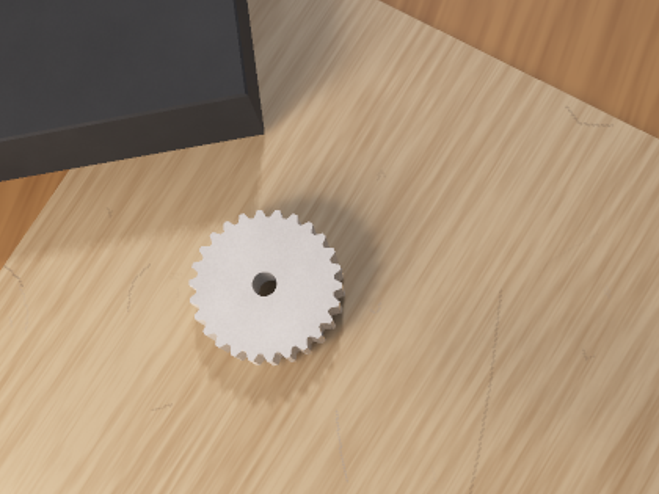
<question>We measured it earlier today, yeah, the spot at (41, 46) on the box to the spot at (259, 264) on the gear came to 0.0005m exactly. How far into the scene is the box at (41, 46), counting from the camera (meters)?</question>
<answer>I'd say 0.251m.</answer>
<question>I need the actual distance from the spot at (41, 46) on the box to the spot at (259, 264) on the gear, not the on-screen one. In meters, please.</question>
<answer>It looks closer to 0.1m, so I'd double-check that 0.0005m.</answer>
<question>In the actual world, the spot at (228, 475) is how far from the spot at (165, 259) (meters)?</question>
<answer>approx 0.075m</answer>
